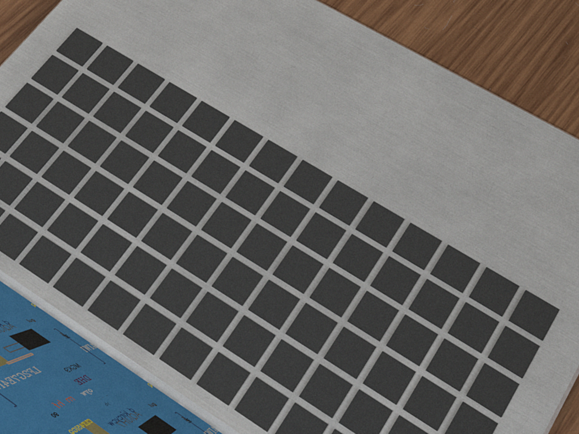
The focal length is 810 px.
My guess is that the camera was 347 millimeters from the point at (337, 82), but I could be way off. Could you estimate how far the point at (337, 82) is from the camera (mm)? approximately 389 millimeters
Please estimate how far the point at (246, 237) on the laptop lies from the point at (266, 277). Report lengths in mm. approximately 20 millimeters
